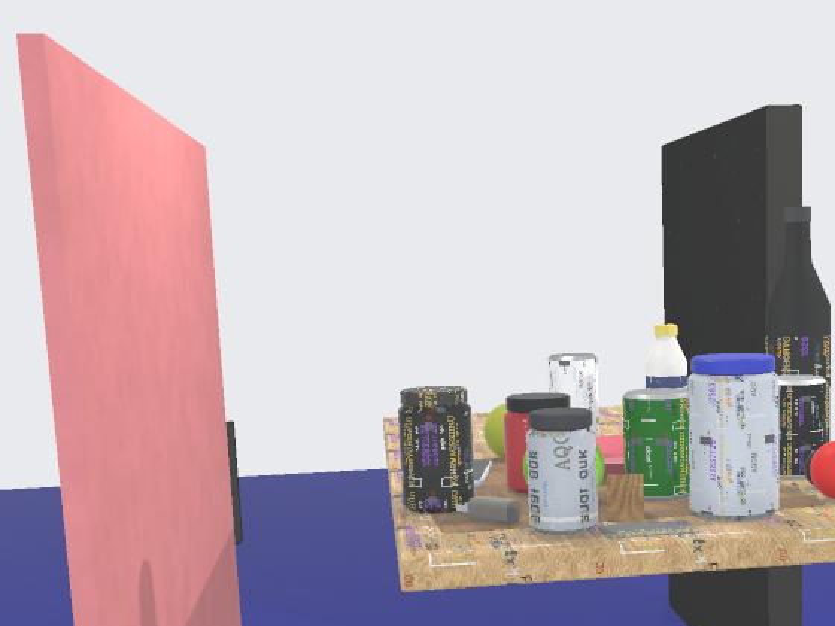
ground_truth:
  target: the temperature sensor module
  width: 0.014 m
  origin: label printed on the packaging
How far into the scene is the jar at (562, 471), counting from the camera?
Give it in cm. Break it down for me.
True size ≈ 6.1 cm
Edge pixels: (529, 472), (596, 470)
Size in the image = √((596 − 529)² + (472 − 470)²) = 67 px
Focal length ≈ 1290 px
Depth = focal length × true size / size in the image = 1290 × 6.1 / 67 = 117.4 cm
